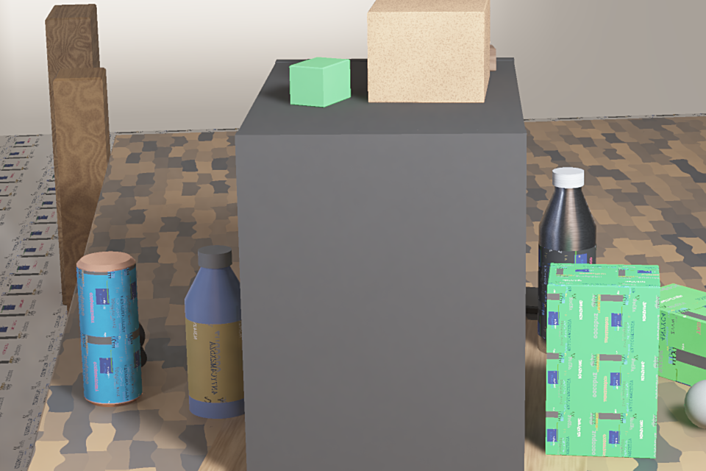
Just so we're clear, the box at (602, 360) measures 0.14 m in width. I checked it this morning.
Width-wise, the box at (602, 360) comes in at 0.14 m.
